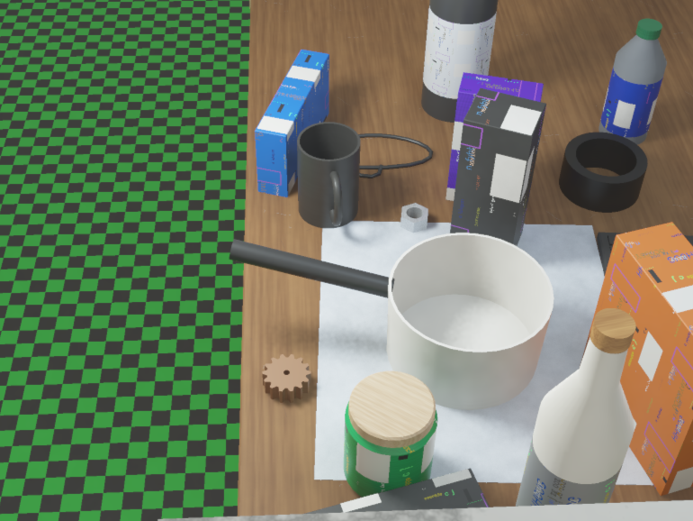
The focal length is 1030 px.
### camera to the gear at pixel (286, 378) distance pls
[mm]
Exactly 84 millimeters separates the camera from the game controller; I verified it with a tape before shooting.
Measured from the camera, the gear at pixel (286, 378) is 1069 millimeters away.

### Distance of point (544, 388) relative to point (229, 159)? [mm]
A string stretched from point (229, 159) to point (544, 388) would measure 1798 millimeters.

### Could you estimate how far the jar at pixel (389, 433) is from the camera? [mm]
The range from the camera to the jar at pixel (389, 433) is 915 millimeters.

